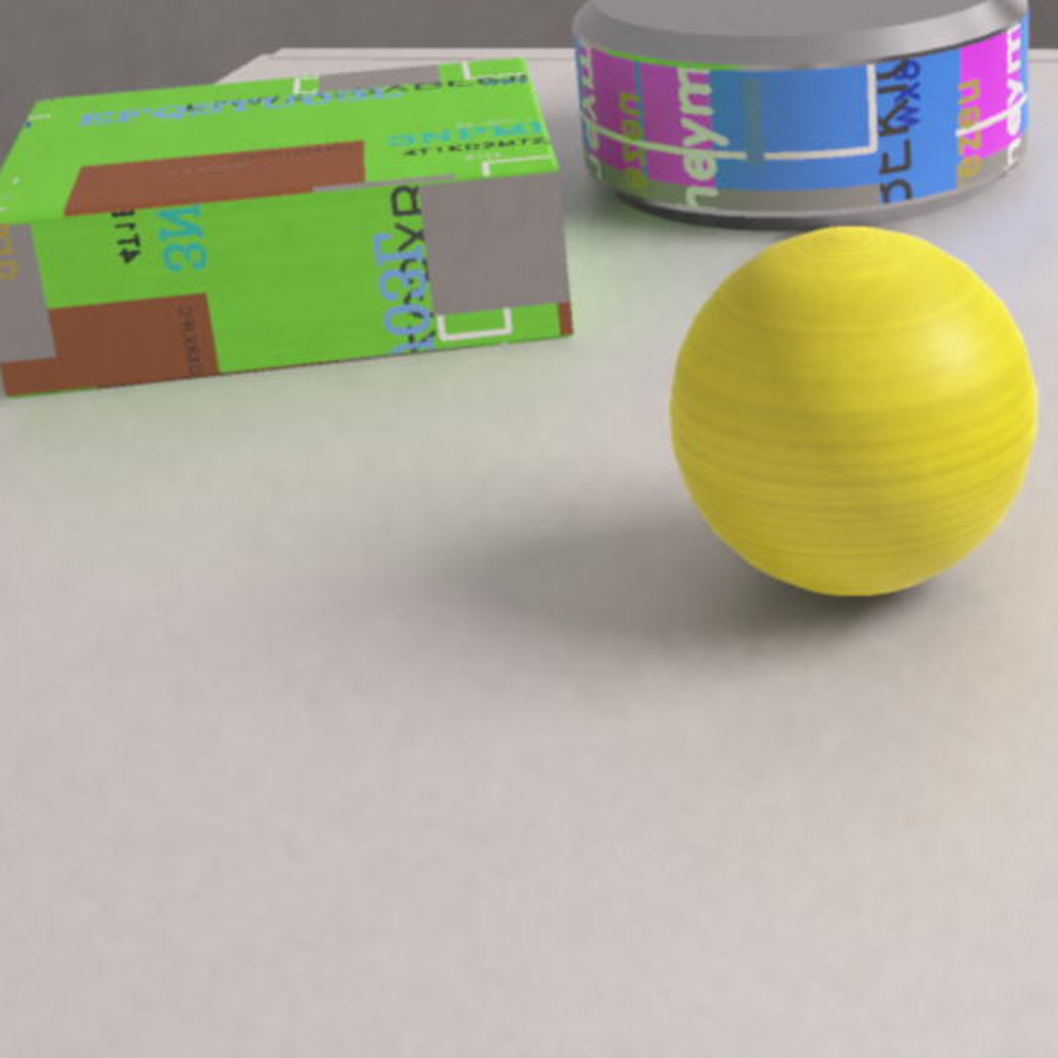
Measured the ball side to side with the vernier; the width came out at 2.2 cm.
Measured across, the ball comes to 2.2 cm.
